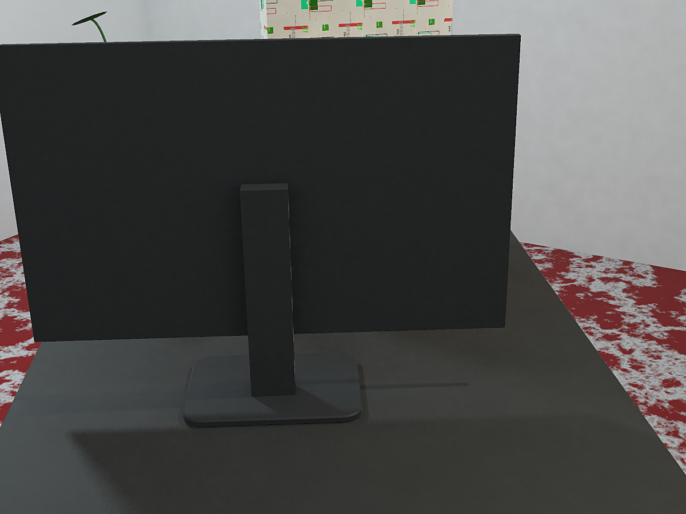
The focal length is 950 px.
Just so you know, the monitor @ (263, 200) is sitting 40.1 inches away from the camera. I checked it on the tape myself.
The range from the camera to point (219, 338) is 50 inches.
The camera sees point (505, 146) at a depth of 40.7 inches.
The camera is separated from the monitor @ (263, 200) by 40.1 inches.
